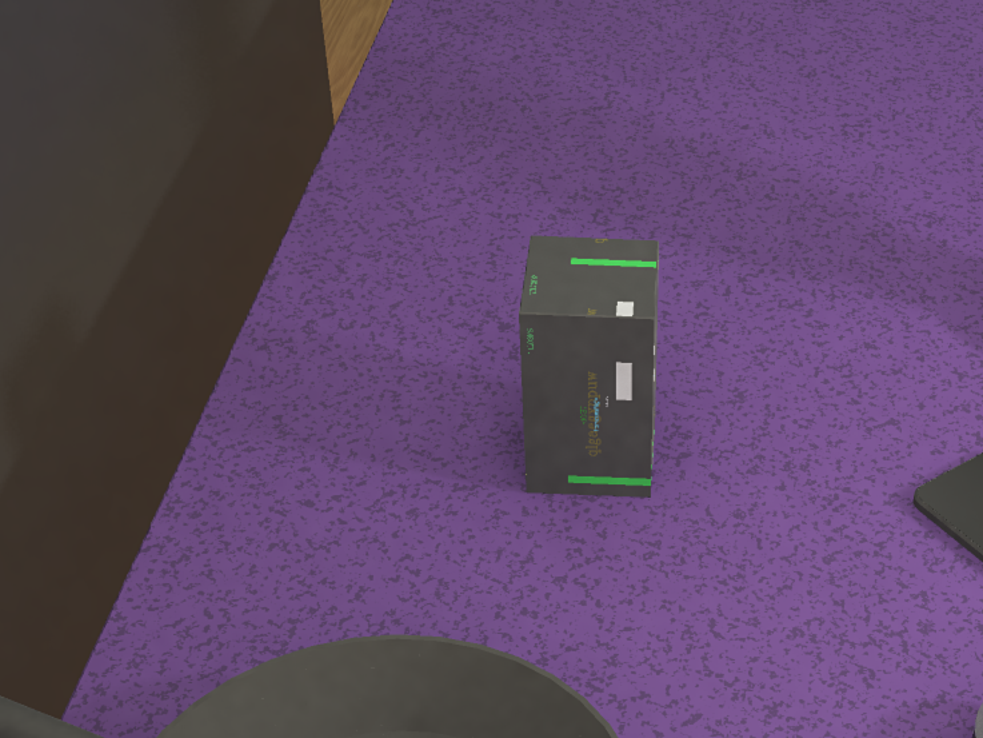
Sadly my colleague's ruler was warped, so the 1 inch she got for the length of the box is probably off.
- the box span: 5.7 inches
